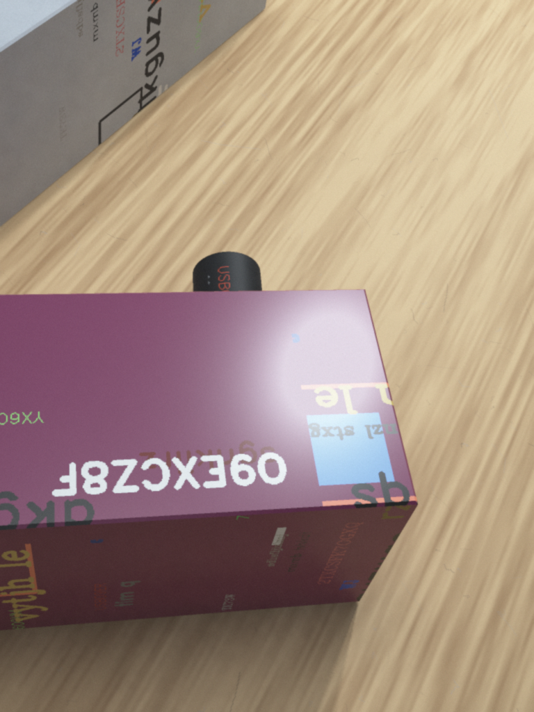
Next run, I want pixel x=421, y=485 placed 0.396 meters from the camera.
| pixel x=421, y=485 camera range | 0.331 meters |
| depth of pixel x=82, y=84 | 0.369 meters |
